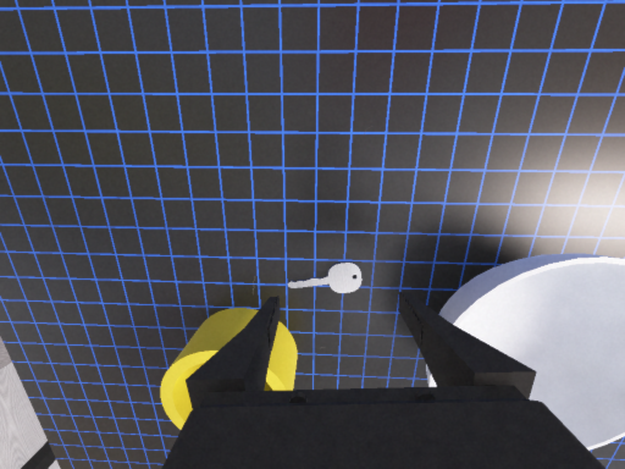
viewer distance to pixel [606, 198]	16.4 cm
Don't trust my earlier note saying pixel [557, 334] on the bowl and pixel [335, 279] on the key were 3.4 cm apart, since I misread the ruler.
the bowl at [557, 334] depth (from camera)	18.9 cm
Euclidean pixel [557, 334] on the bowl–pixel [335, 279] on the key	18.4 cm
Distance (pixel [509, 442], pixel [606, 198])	21 cm
